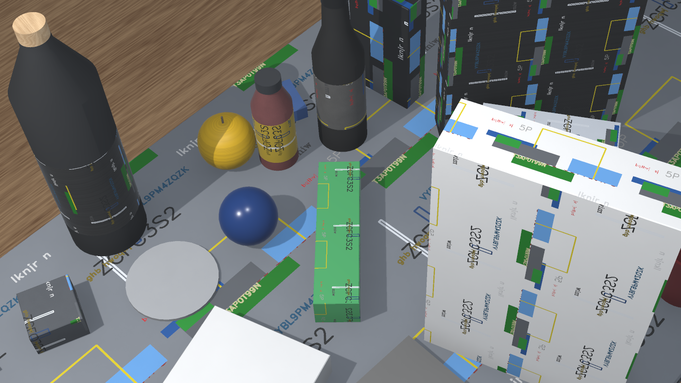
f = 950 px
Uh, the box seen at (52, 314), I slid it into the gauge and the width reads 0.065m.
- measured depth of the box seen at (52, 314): 1.11m
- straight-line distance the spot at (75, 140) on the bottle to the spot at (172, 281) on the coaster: 0.228m
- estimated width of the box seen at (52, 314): 0.065m
